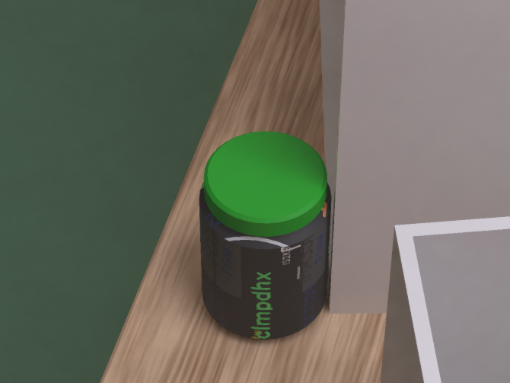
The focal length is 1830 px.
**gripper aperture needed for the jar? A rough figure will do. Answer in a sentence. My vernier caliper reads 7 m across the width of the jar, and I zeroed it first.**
Roughly 7 centimeters. The 7 m figure must have the wrong number or unit.

